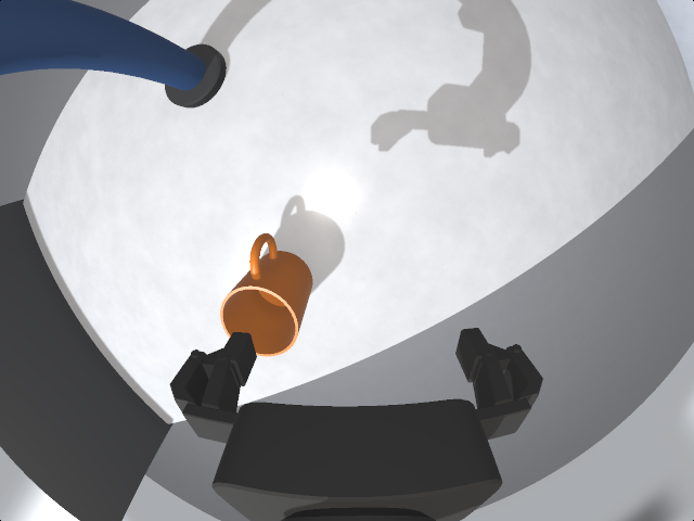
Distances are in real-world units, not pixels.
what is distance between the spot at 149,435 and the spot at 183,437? approximately 1976 mm
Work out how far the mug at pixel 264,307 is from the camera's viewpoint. approximately 347 mm
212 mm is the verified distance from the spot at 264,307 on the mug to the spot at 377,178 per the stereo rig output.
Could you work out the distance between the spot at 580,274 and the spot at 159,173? approximately 1760 mm
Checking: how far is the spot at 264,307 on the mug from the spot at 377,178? 212 mm
